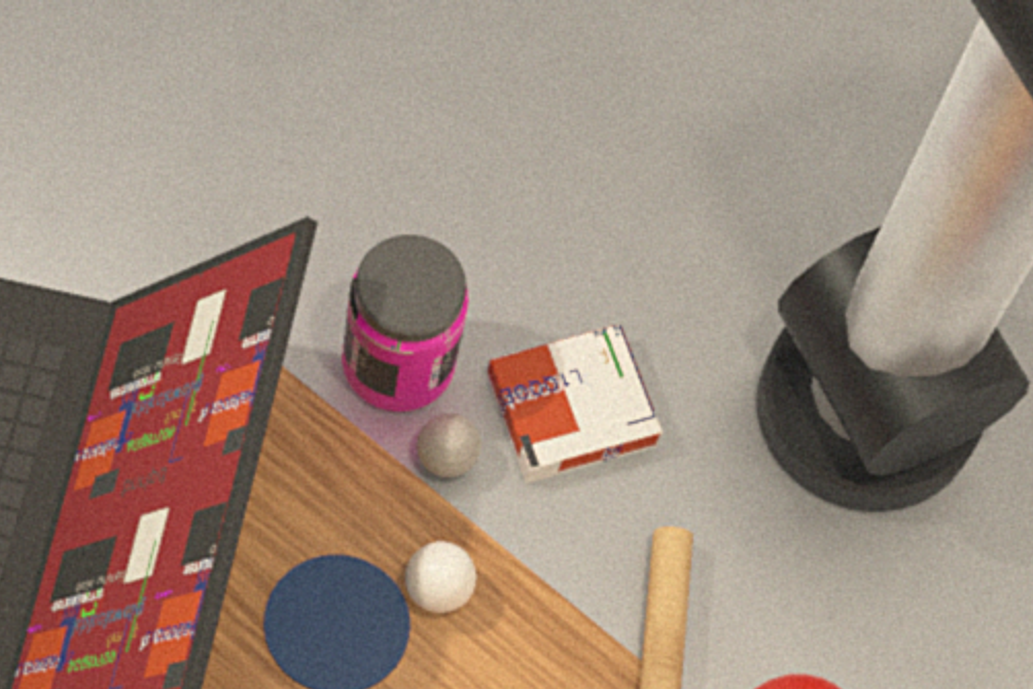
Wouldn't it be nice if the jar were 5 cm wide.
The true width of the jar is 7 cm.
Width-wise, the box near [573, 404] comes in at 9 cm.
